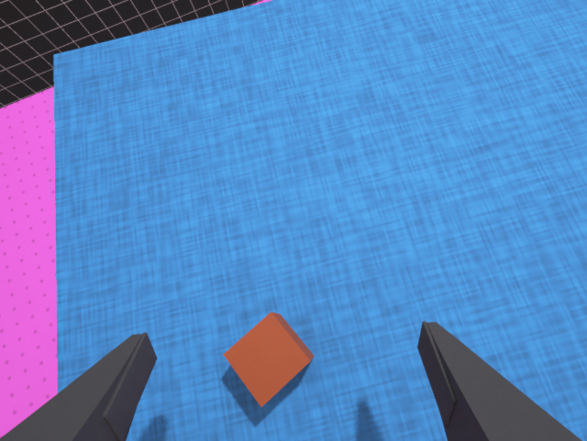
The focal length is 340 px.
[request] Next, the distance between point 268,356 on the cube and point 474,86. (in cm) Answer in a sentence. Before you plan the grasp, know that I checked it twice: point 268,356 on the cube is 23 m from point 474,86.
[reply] I think there's been a mix-up: it looks like 23 cm, not 23 m.
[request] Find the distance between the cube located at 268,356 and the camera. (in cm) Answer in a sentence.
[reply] I'd estimate 17.2 cm.
